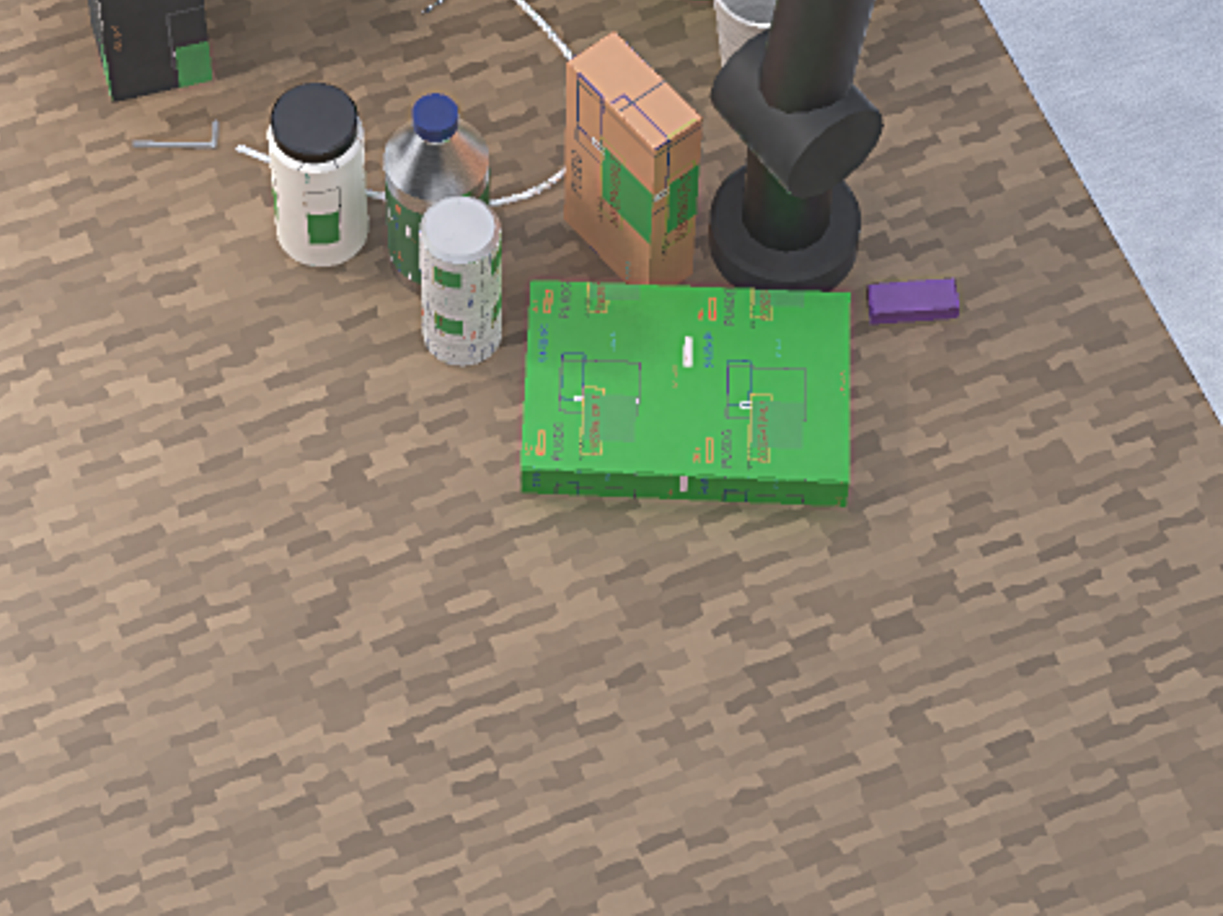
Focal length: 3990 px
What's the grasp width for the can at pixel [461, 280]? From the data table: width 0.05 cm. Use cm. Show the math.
0.05 cm can't be right, so I'll go by the picture.
Depth ≈ 261.0 cm
Opposite edges: (422, 282), (500, 282)
Span in pixels = 500 - 422 = 78 px
True span = depth · span in pixels / focal length = 261.0 · 78 / 3990 = 5.1 cm
